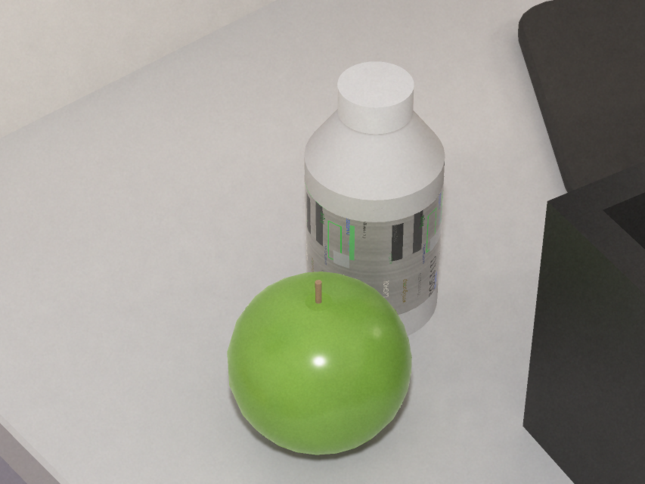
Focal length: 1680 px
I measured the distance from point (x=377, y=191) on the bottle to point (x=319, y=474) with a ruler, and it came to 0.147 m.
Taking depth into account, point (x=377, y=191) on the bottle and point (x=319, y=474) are 0.147 m apart.
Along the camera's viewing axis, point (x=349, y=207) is 0.859 m out.
